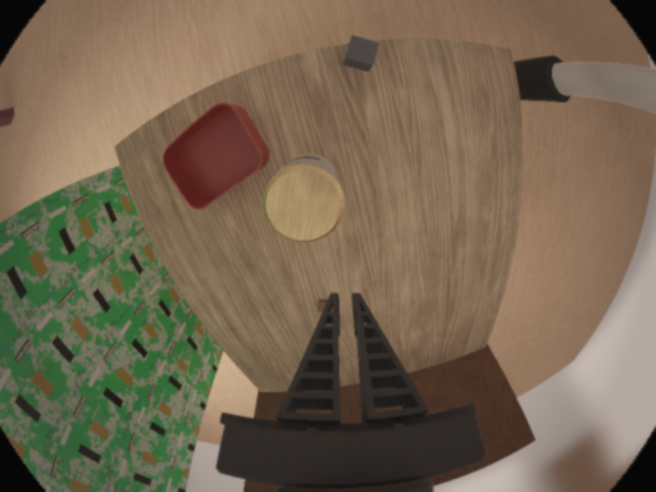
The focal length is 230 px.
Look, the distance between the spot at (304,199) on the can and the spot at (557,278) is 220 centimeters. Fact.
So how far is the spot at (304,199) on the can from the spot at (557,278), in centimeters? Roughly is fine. It's 220 centimeters, as stated.
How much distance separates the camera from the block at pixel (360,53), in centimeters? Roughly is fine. Depth: 19 centimeters.
